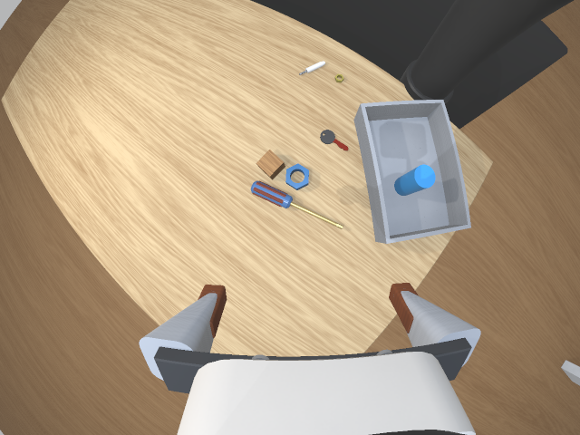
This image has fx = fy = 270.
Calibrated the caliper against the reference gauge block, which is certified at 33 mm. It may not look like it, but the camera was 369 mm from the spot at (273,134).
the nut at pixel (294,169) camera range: 350 mm
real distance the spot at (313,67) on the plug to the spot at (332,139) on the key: 117 mm
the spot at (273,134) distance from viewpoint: 369 mm
